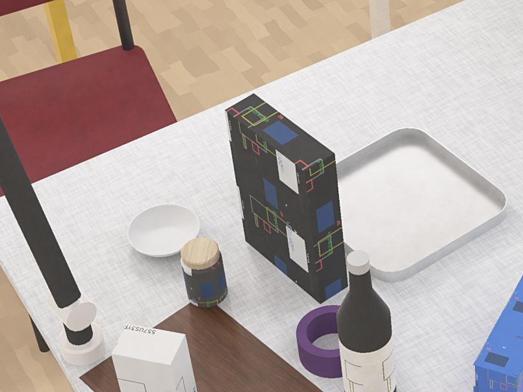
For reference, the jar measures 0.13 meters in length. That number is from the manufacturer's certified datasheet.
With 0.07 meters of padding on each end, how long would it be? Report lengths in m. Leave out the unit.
0.27

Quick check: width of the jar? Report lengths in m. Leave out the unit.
0.07

